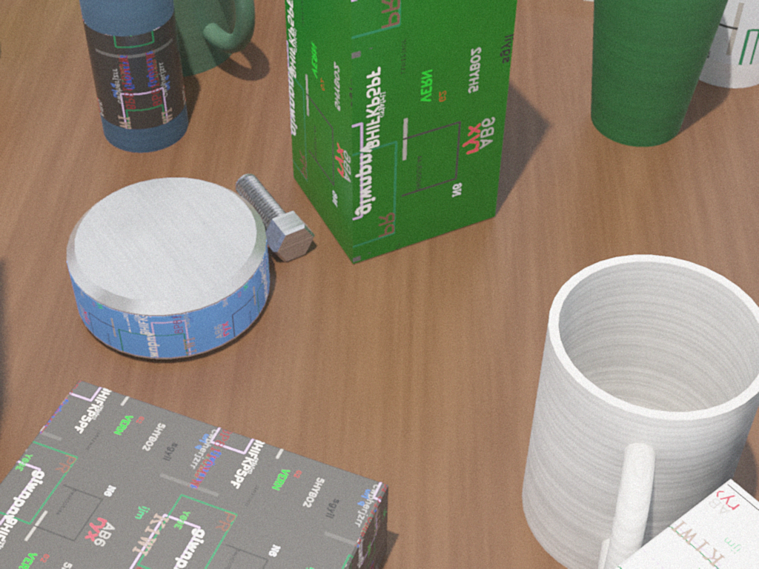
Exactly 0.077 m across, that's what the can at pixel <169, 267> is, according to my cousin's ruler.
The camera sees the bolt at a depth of 0.529 m.
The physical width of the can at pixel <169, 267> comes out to 0.077 m.
